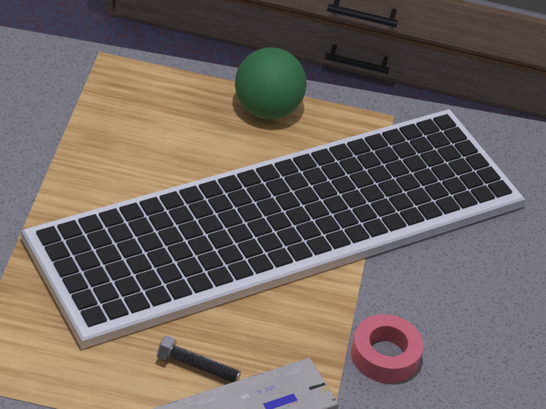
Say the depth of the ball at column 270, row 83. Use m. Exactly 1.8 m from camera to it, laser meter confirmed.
1.8
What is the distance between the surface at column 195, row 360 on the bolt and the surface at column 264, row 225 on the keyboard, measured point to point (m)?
0.2
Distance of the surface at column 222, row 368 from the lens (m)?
1.56
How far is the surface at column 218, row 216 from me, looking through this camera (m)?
1.71
